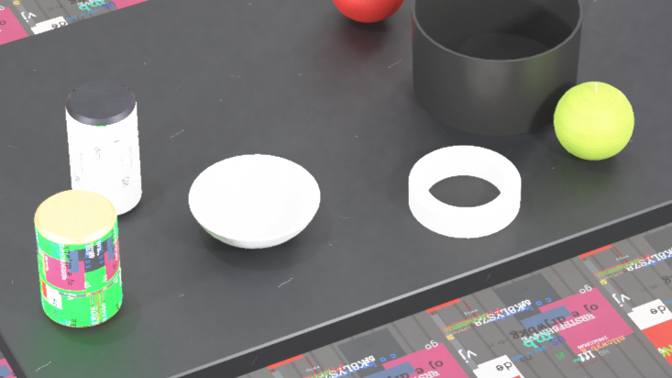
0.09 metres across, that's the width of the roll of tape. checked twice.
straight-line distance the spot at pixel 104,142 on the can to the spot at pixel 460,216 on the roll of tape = 0.29 metres
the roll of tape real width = 0.09 metres
